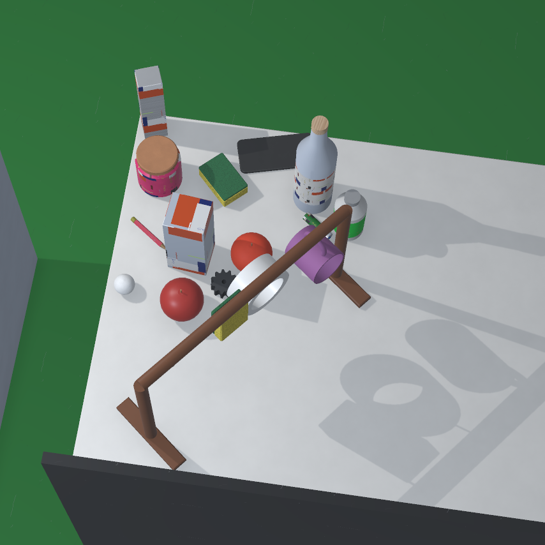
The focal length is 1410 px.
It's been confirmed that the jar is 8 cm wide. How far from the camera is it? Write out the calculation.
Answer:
True size = 8.0 cm (your figure)
Endpoints: (136, 169), (181, 163)
Apparent size = √((181 - 136)² + (169 - 163)²) = 45 px
Distance from the camera = focal length × true size / apparent size = 1410 × 8.0 / 45 = 250.7 cm
